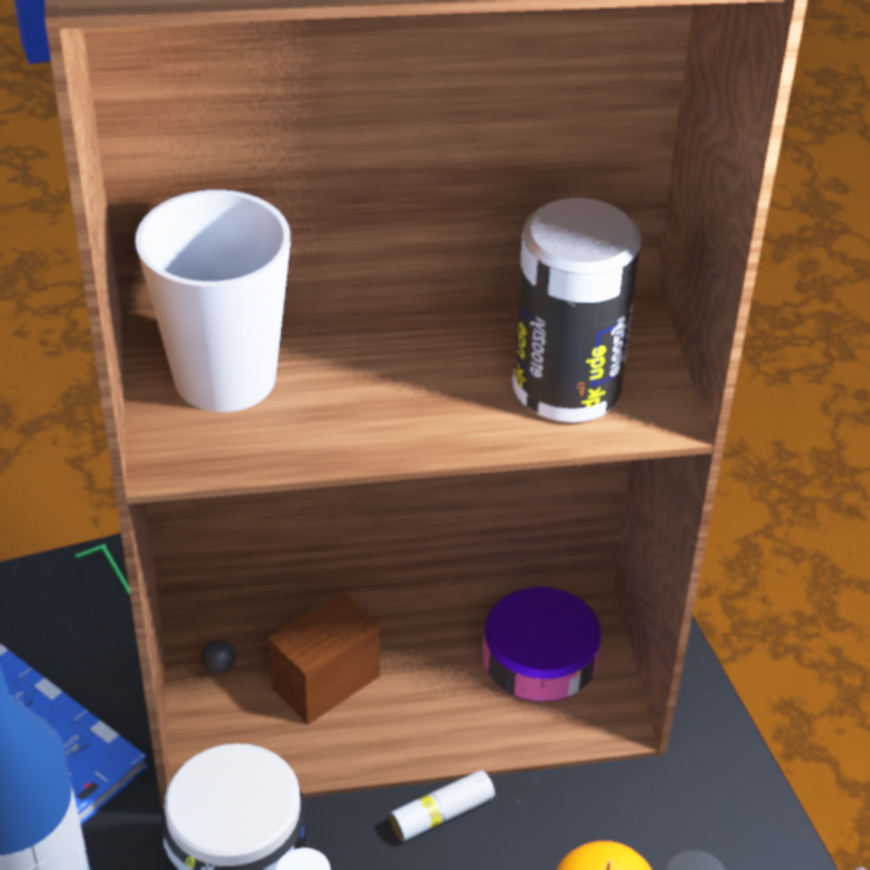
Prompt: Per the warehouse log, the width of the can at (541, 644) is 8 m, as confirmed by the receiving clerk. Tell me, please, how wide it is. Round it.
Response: About 8 cm, going by the photo. Is 8 m a typo?

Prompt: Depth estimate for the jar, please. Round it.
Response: Approx. 112 cm

